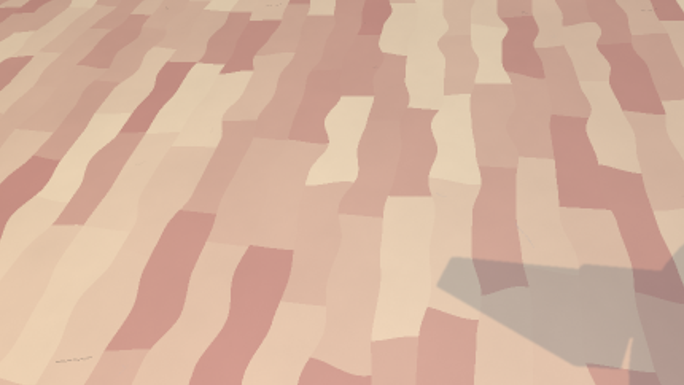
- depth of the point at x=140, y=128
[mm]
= 340
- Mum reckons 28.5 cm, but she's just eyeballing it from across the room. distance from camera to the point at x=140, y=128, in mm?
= 340
